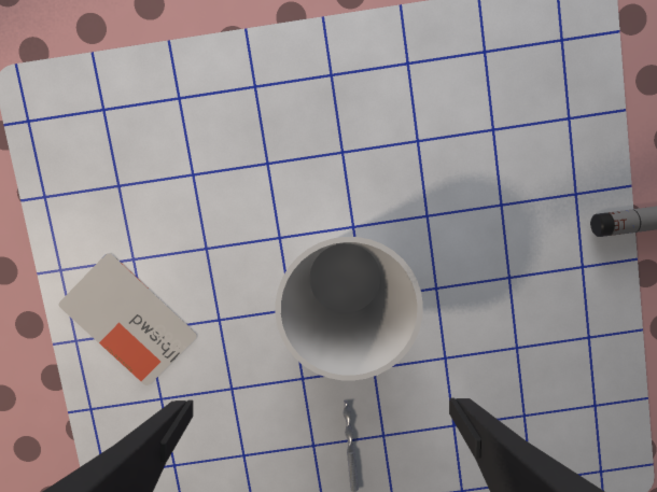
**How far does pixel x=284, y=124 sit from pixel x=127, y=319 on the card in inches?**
My estimate is 6.9 inches.

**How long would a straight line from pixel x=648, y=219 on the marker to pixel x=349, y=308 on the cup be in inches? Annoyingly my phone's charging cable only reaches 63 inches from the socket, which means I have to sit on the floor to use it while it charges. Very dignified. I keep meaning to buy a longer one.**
Straight line: 8.2 inches.

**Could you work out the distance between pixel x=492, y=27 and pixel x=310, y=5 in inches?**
About 4.8 inches.

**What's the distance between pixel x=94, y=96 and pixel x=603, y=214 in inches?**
Around 13.8 inches, point to point.

